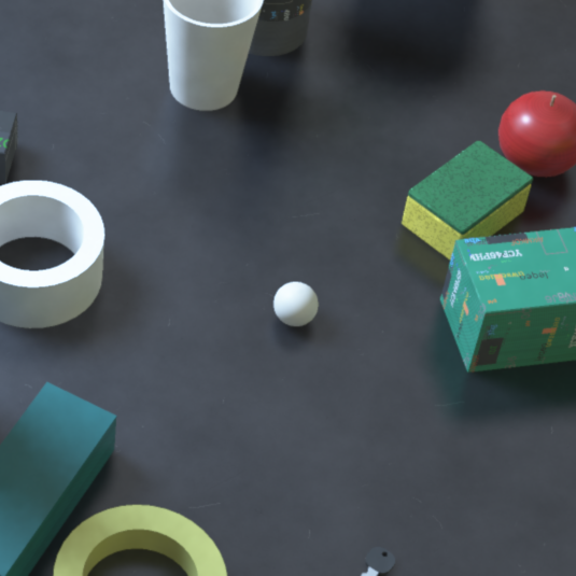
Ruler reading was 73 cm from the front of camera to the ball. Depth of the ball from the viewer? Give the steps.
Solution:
Distance from the camera = 73.0 cm, as given
Answer: 73.0 cm
